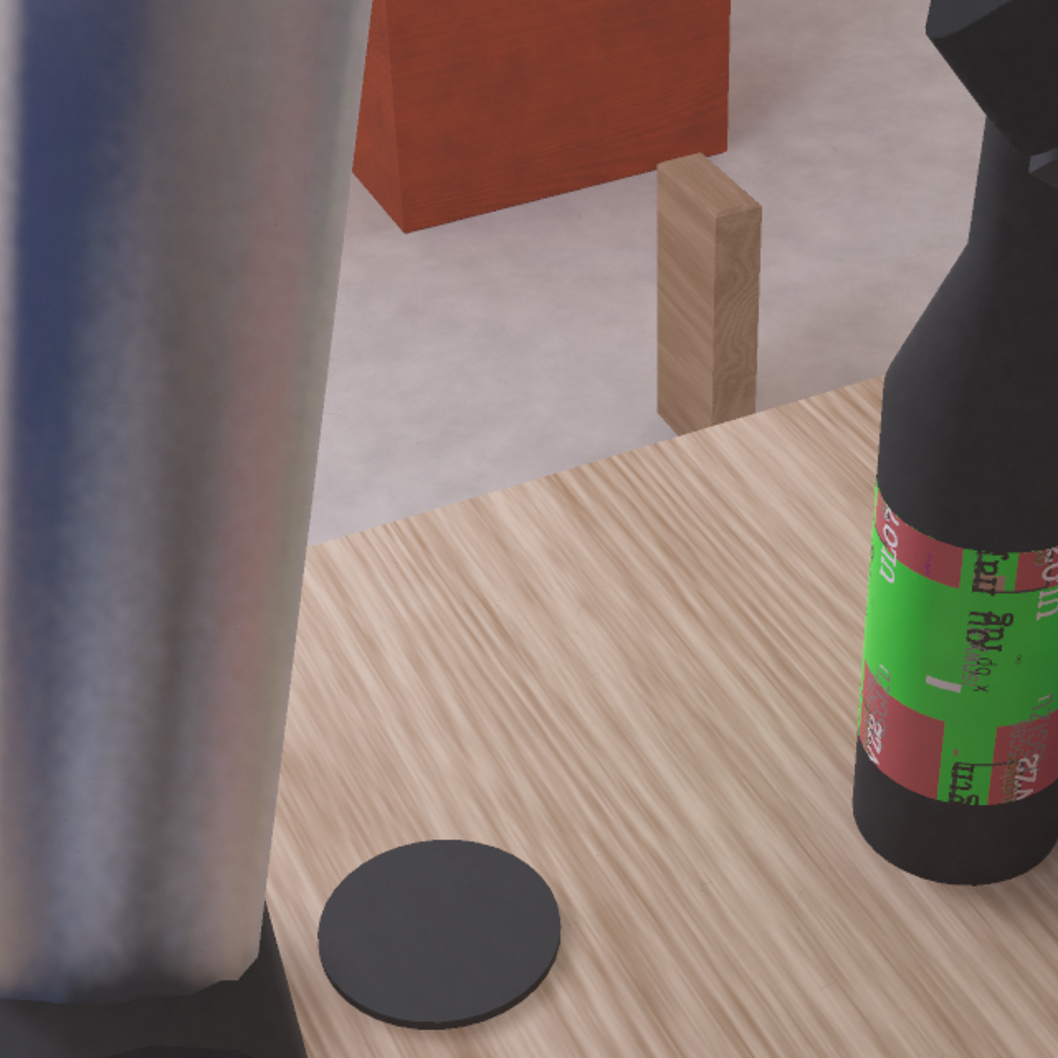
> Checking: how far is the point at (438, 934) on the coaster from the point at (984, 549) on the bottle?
As the crow flies, the point at (438, 934) on the coaster to the point at (984, 549) on the bottle is 0.233 m.
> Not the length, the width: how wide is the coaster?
The span of the coaster from edge to edge is 0.084 m.
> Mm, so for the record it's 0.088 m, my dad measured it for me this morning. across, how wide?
In reality, the coaster is 0.088 m wide.
